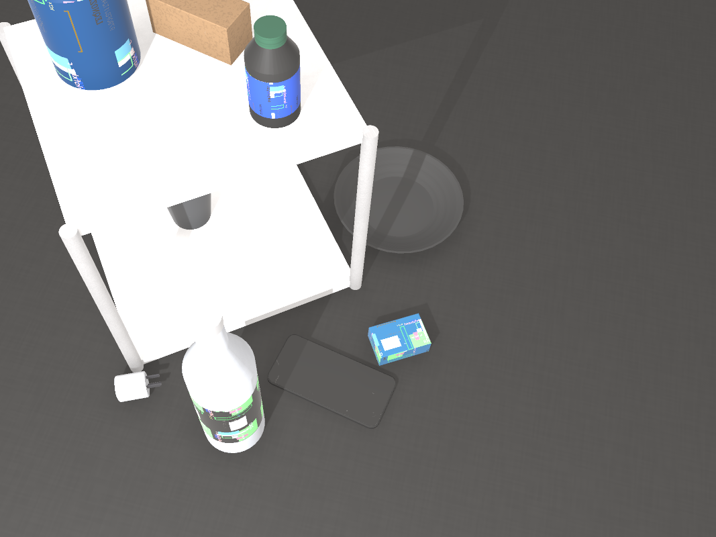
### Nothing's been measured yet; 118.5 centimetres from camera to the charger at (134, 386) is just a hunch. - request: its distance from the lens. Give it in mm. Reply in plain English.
944 mm, roughly.

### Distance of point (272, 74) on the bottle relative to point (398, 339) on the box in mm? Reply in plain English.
roughly 415 mm

